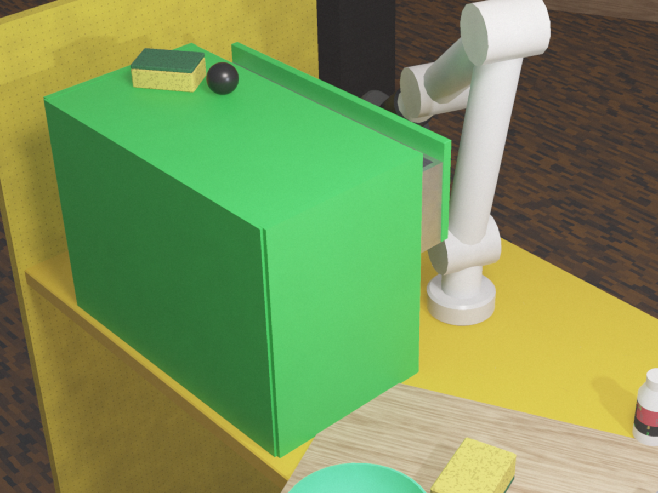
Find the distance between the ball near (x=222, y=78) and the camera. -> 1.62 metres
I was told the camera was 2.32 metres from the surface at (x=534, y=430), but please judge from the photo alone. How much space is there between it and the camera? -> 1.58 metres
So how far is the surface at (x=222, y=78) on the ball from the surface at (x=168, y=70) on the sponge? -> 0.08 metres
